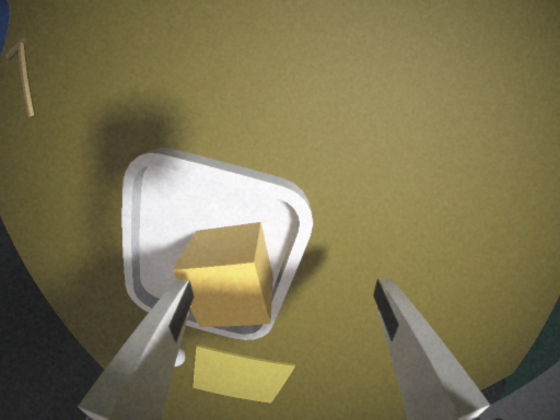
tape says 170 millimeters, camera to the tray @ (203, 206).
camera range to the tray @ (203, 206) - 170 millimeters
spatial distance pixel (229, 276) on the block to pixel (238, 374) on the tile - 193 millimeters
